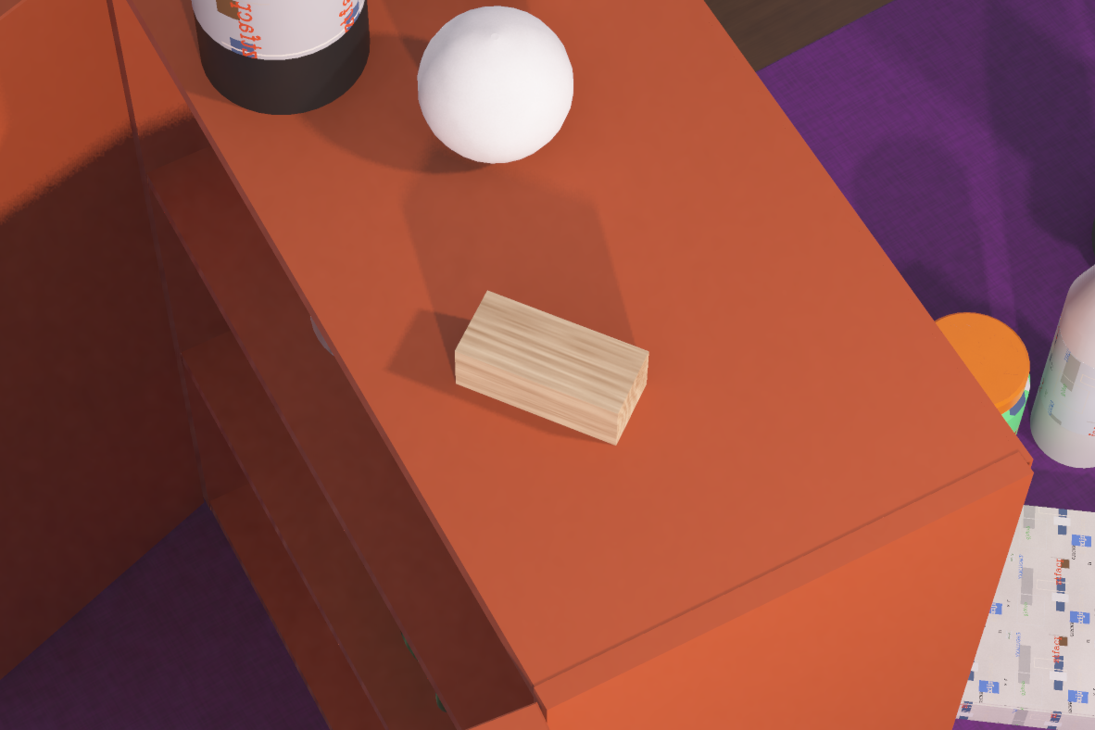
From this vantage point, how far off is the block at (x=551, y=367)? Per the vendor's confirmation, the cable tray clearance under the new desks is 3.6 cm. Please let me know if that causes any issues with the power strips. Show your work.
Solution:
True span: about 7.5 cm
Opposite edges: (464, 333), (637, 400)
Span in pixels = sqrt((637 - 464)^2 + (400 - 333)^2) = 186 px
Focal length: about 2880 px
Distance = focal length * true span / span in pixels = 2880 * 7.5 / 186 = 116.1 cm
